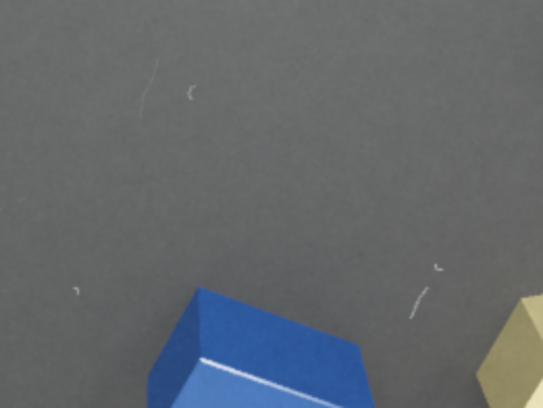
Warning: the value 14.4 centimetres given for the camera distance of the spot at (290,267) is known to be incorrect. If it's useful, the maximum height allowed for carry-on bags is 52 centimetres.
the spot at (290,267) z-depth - 20.7 centimetres
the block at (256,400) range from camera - 19.4 centimetres
